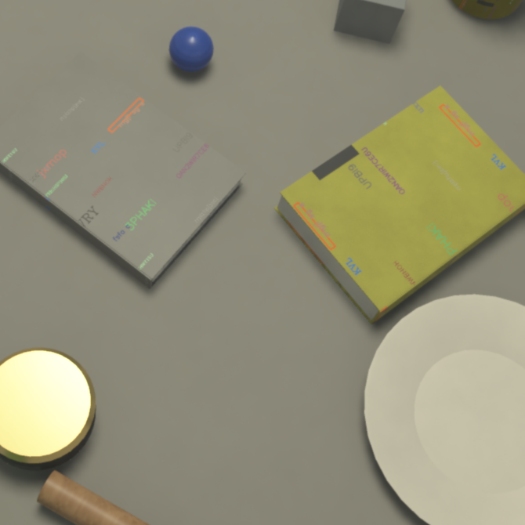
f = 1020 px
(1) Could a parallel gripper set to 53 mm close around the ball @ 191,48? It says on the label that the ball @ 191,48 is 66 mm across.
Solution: No
